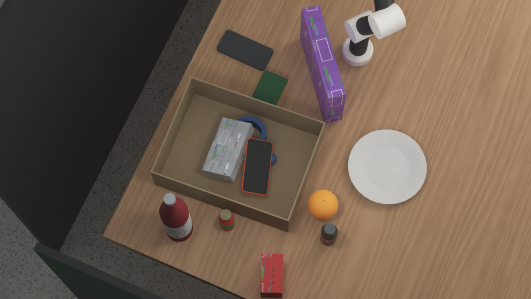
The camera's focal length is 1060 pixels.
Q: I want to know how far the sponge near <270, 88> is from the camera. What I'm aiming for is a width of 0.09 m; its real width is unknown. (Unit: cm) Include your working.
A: Real size ≈ 7.6 cm
Edges: (258, 82), (282, 94)
Size in the image = √((282 − 258)² + (94 − 82)²) = 27 px
Distance = focal length × real size / size in the image = 1060 × 7.6 / 27 = 298.4 cm
